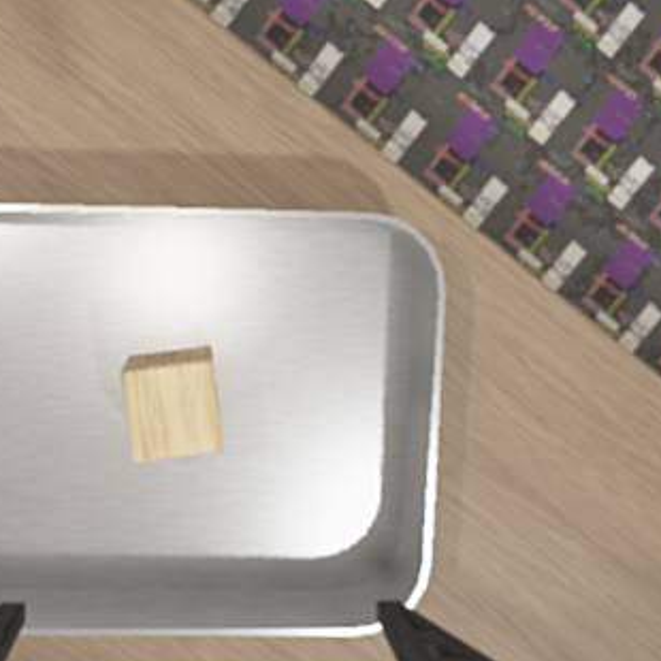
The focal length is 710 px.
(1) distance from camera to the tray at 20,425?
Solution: 318 mm
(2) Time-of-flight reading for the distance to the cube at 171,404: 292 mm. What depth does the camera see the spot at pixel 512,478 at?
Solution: 372 mm
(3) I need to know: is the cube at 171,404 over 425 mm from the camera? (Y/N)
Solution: N
